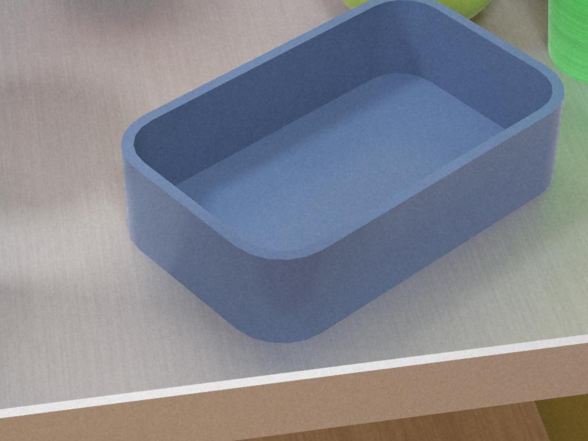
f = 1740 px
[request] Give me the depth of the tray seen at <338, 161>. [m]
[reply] ~0.661 meters
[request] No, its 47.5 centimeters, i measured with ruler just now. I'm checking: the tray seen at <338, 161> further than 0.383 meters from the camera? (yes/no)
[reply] yes
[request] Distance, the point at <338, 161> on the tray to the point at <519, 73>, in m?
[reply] ~0.055 meters
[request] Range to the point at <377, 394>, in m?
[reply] ~0.426 meters
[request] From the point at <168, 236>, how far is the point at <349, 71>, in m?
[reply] ~0.089 meters
